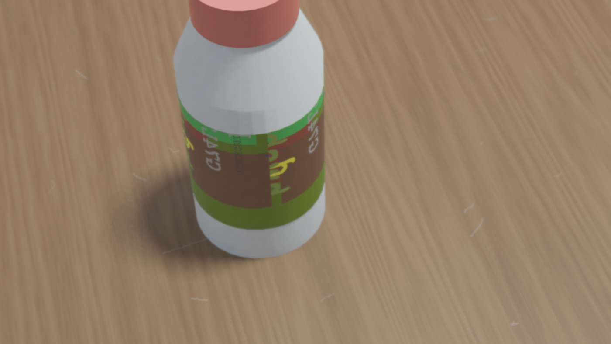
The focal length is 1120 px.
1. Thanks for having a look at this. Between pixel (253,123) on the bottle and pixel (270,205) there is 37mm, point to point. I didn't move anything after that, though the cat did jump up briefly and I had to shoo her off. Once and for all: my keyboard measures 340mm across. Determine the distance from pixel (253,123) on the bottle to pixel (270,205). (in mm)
37
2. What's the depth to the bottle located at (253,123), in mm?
309
